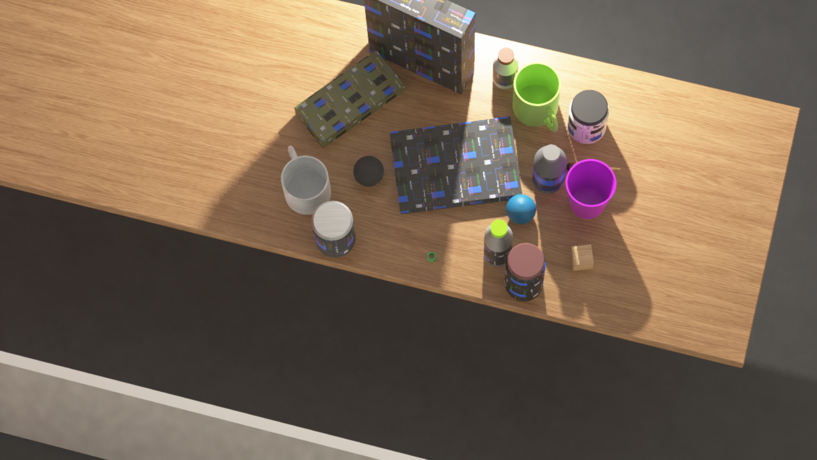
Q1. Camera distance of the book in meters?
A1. 3.83

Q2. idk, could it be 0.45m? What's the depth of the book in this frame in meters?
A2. 3.83

